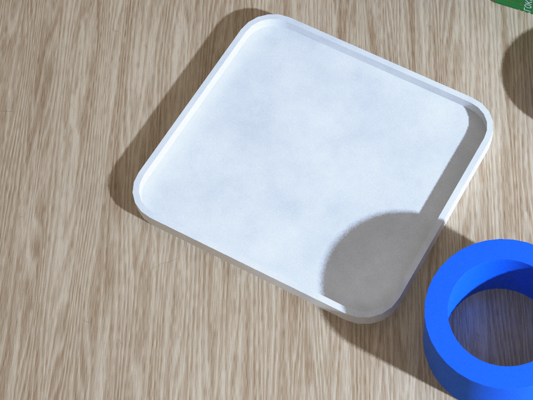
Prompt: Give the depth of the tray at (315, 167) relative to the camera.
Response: 0.89 m

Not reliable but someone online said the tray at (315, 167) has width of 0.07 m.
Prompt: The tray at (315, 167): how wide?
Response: 0.21 m

